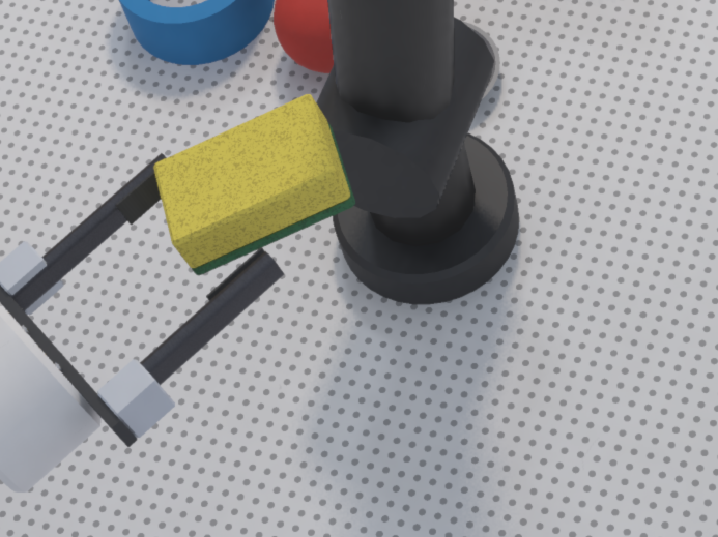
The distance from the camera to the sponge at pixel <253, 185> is 1060 mm.
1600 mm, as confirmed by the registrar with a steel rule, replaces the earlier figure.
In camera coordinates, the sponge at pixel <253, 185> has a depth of 1600 mm.
